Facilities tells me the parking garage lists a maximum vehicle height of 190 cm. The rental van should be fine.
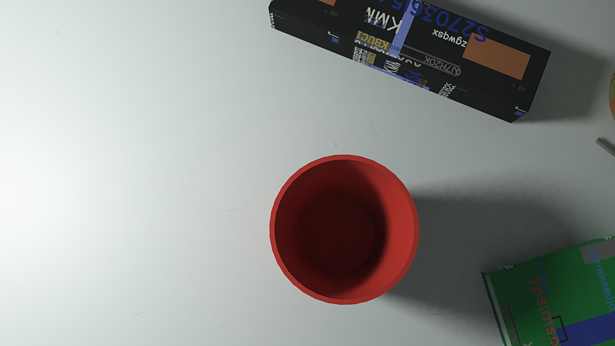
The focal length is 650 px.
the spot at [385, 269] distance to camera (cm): 40.3
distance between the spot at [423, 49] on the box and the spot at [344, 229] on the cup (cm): 14
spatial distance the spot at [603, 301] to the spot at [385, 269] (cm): 16.4
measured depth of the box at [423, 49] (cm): 45.1
